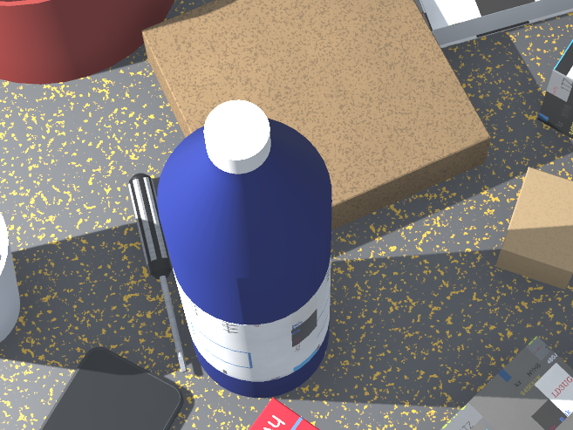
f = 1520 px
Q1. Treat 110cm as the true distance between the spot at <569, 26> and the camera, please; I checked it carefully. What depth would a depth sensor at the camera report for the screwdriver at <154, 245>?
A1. 102.7cm

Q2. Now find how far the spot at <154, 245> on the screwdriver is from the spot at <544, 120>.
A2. 28.7cm

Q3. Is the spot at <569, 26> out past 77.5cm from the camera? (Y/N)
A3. Y

